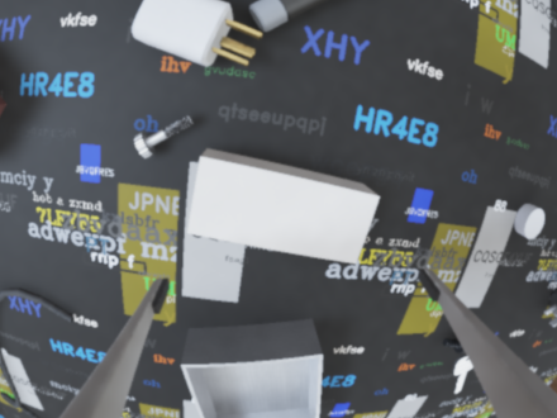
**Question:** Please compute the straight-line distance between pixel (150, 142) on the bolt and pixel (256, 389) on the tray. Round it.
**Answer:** Around 18 centimeters.

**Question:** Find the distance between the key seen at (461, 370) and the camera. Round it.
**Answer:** Around 22 centimeters.

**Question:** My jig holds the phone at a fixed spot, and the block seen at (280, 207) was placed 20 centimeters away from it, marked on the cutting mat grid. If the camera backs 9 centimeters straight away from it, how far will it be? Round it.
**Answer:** 29 centimeters.

